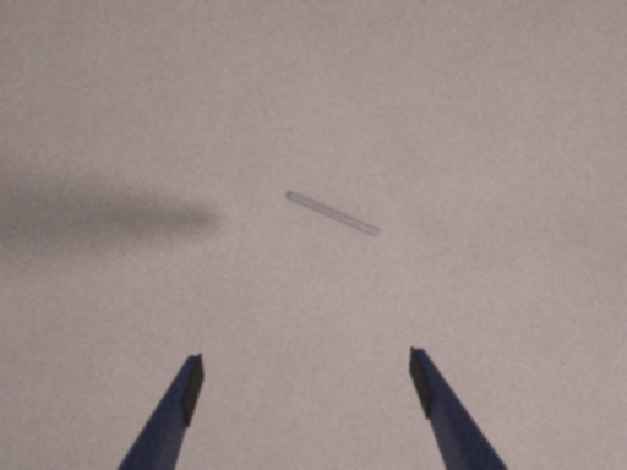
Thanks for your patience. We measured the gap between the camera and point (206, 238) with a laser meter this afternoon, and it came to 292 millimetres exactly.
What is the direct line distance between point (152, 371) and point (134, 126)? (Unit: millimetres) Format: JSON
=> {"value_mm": 167}
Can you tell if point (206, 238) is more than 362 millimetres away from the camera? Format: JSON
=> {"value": false}
